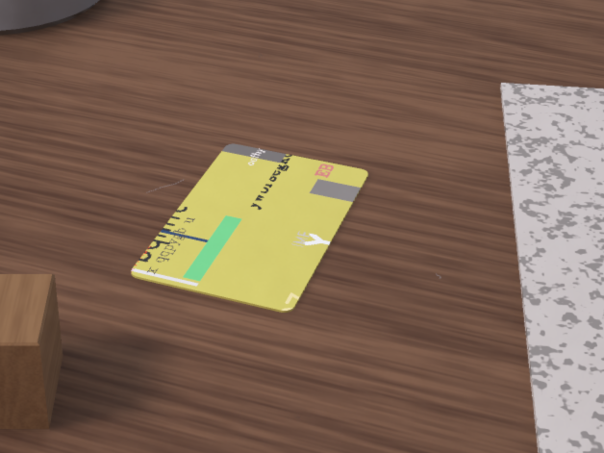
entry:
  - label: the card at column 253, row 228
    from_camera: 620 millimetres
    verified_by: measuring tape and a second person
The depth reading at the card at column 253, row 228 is 620 millimetres.
